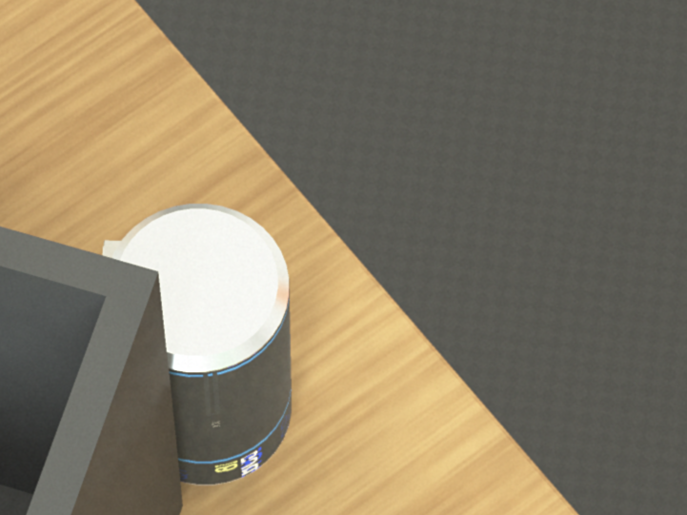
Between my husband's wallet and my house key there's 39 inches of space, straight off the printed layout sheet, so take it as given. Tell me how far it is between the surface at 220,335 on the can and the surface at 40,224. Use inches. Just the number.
6.9

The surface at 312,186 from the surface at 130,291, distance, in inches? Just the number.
50.7

